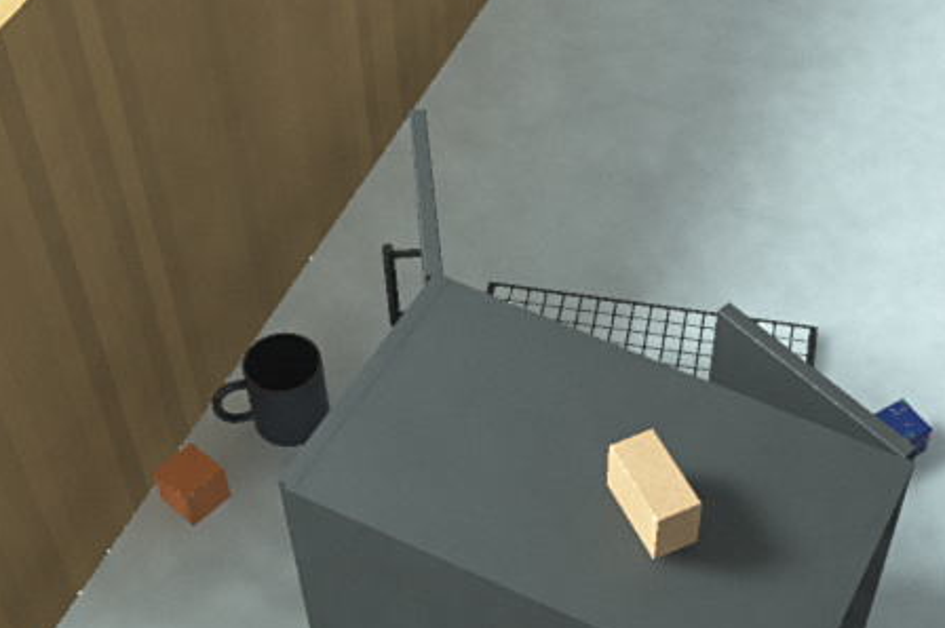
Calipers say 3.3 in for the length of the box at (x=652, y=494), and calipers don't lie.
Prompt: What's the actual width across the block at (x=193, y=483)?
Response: 2.4 in

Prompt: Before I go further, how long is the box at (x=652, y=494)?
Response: 3.3 in

